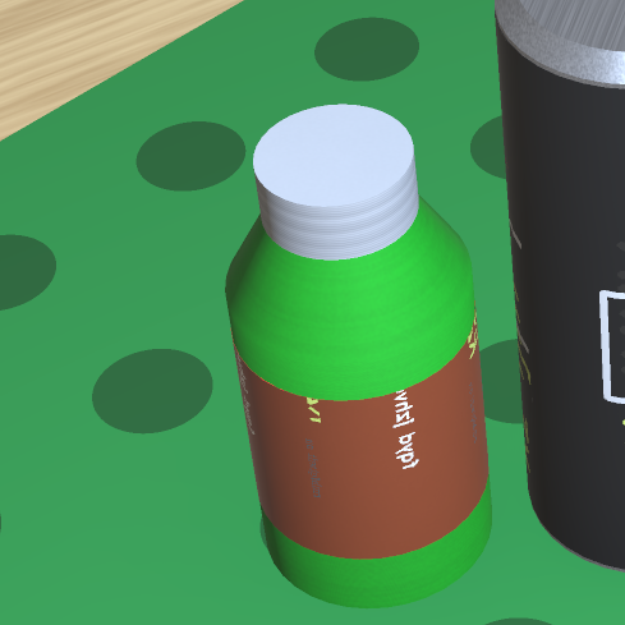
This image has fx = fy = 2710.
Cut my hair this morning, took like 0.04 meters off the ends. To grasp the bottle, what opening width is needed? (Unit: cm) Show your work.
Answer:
Distance from the camera ≈ 52.3 cm
Edges: (238, 374), (477, 338)
Span in pixels = √((477 − 238)² + (374 − 338)²) = 242 px
Actual span = distance from the camera × span in pixels / focal length = 52.3 × 242 / 2710 = 4.7 cm
